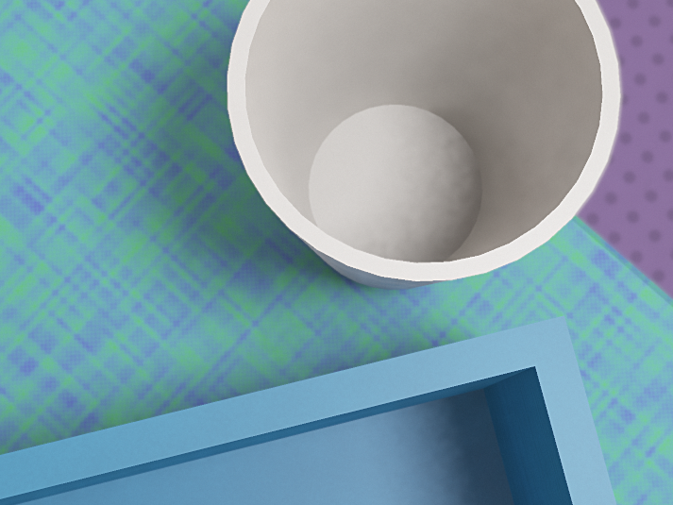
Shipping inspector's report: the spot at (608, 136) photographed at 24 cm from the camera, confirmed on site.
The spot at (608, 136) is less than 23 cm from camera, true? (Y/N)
N
